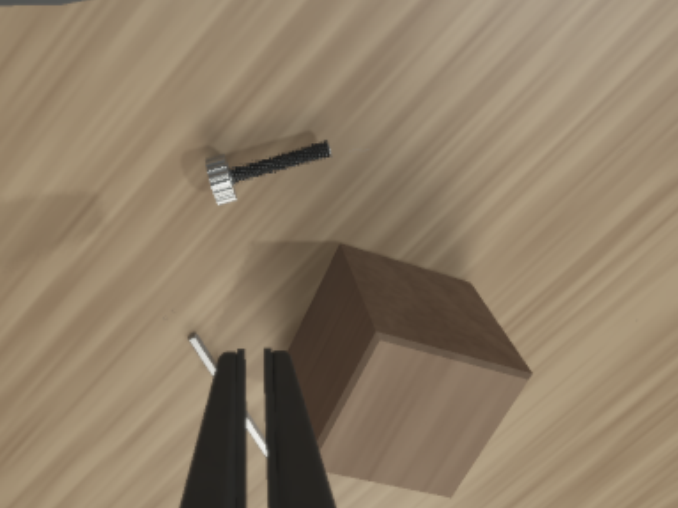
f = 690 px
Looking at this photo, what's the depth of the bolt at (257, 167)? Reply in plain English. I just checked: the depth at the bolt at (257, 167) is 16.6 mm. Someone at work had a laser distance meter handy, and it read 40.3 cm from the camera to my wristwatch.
16.6 mm can't be right. It looks like about 16.6 cm.
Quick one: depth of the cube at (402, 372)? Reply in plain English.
That's 16.1 cm.
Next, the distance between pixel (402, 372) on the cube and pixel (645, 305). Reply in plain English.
That's roughly 10 cm.
